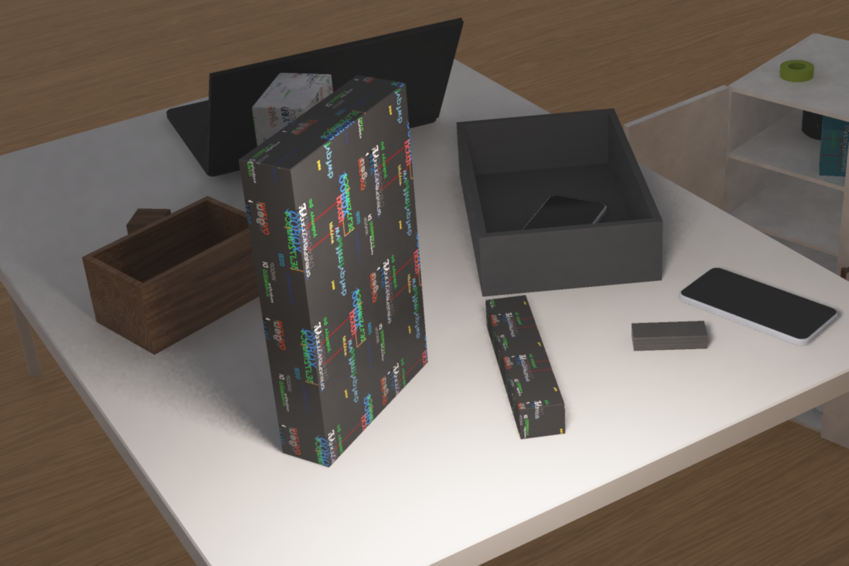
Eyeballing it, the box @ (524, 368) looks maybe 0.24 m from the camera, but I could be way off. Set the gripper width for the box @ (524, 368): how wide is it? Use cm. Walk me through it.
Distance from the camera ≈ 139.8 cm
Edges: (500, 374), (547, 360)
Apparent size = sqrt((547 - 500)^2 + (374 - 360)^2) = 49 px
Focal length ≈ 1420 px
Actual size = distance from the camera * apparent size / focal length = 139.8 * 49 / 1420 = 4.8 cm
